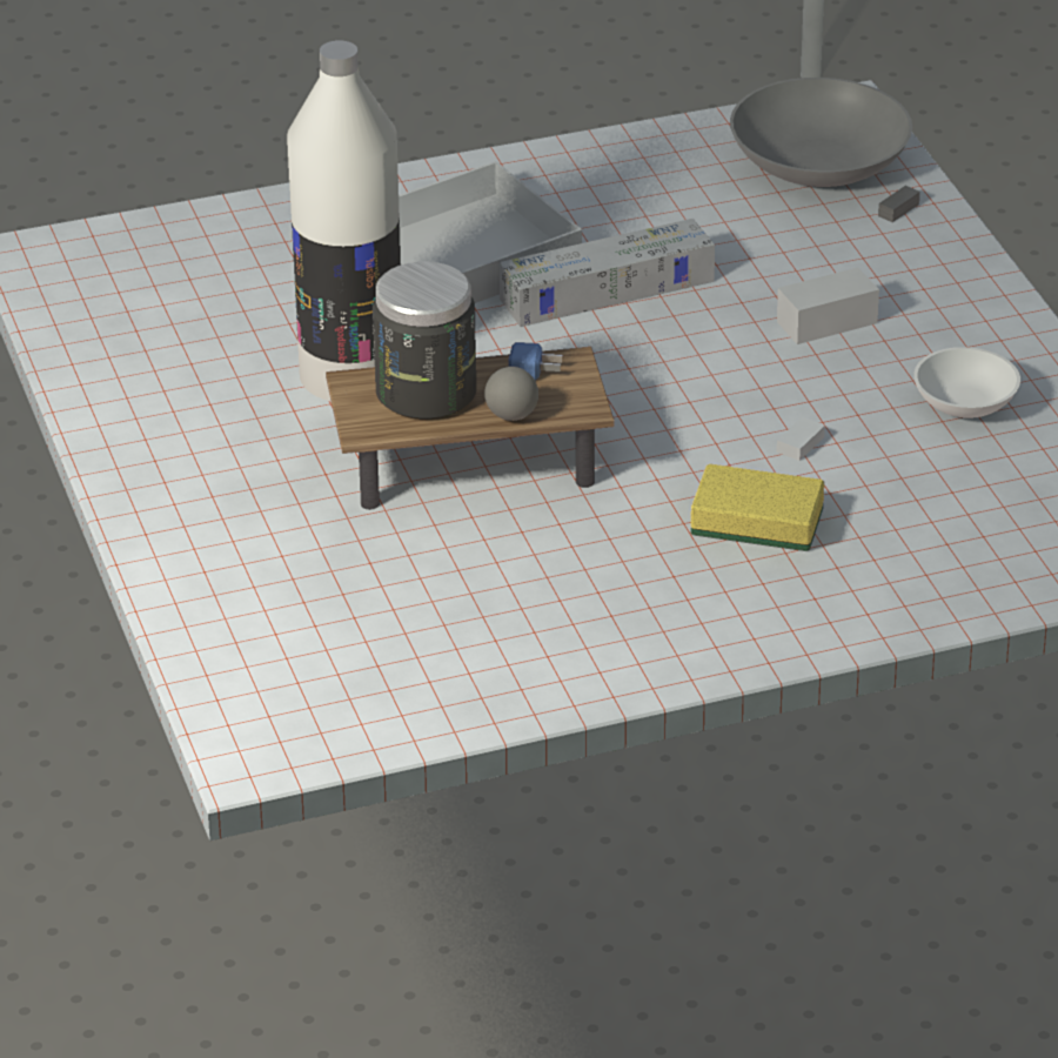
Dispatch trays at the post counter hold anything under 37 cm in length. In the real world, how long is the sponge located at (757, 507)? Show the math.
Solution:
Distance from the camera ≈ 320.0 cm
Opposite edges: (695, 498), (819, 516)
Apparent span = sqrt((819 - 695)^2 + (516 - 498)^2) = 125 px
Focal length ≈ 4040 px
True span = distance from the camera * apparent span / focal length = 320.0 * 125 / 4040 = 9.9 cm
